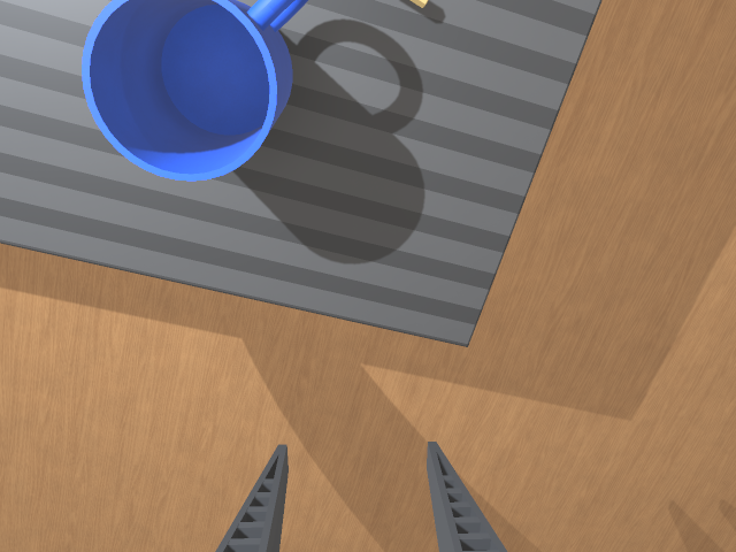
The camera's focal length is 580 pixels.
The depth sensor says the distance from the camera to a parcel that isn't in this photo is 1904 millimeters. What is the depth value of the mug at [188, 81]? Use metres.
0.329
